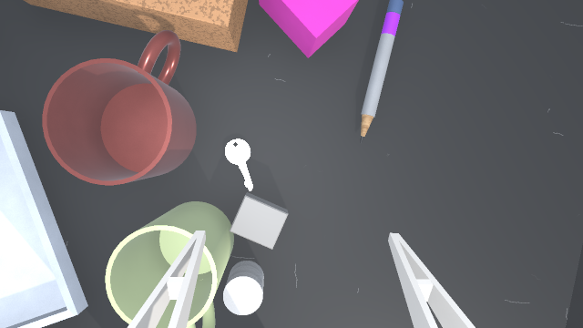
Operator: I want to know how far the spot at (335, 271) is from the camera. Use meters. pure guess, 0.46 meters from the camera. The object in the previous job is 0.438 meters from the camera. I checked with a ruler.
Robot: 0.343 meters
